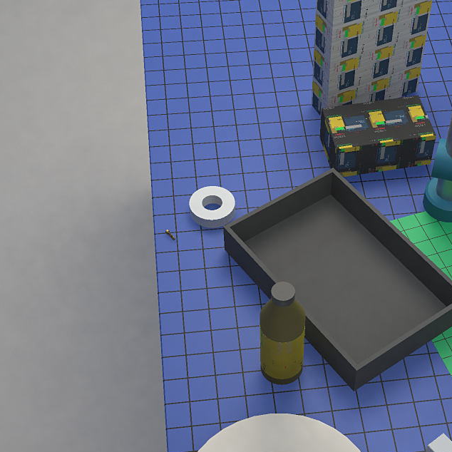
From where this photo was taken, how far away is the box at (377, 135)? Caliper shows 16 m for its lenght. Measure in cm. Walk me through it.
16 m can't be right, so I'll go by the picture.
Physical size ≈ 18.4 cm
Endpoints: (321, 144), (433, 129)
Apparent size = √((433 − 321)² + (144 − 129)²) = 113 px
Focal length ≈ 930 px
Depth = focal length × physical size ÷ apparent size = 930 × 18.4 ÷ 113 = 151.4 cm
